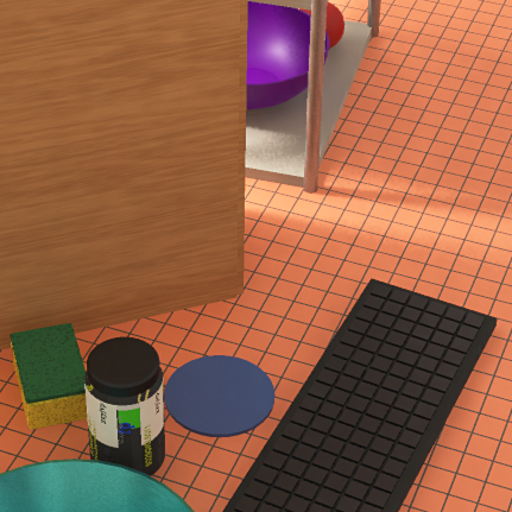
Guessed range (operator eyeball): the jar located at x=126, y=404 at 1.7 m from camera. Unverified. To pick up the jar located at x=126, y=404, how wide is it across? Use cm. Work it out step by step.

Distance from the camera ~ 131.8 cm
Edges: (86, 408), (162, 405)
Size in pixels = sqrt((162 - 86)**2 + (408 - 405)**2) = 76 px
Focal length ~ 1570 px
Actual size = distance from the camera * size in pixels / focal length = 131.8 * 76 / 1570 = 6.4 cm
